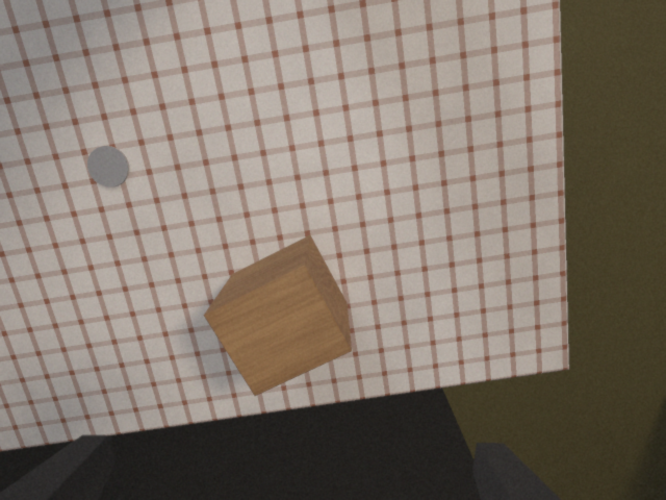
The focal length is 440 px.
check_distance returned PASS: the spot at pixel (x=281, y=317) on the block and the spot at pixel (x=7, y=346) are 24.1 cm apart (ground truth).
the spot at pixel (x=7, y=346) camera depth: 33.9 cm
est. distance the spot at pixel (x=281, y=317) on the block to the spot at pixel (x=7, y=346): 24.1 cm
